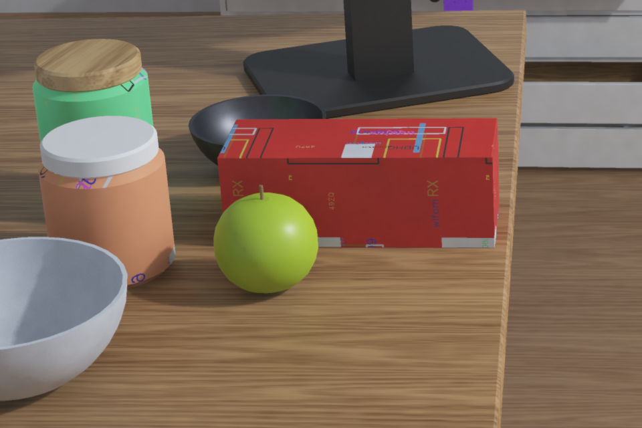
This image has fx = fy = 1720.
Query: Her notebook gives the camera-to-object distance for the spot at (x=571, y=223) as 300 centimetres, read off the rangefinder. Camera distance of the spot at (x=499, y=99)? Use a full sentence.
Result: The z-distance from the camera to the spot at (x=499, y=99) is 149.2 centimetres.
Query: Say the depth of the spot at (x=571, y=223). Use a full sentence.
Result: The spot at (x=571, y=223) is at a depth of 300 centimetres.
